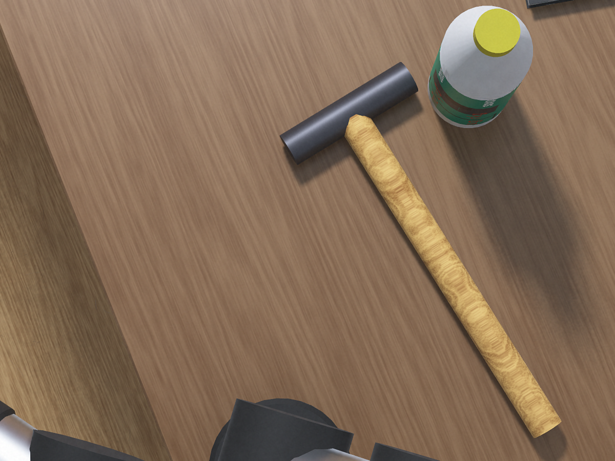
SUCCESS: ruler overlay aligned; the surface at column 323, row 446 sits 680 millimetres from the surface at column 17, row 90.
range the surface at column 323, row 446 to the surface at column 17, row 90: 680 millimetres
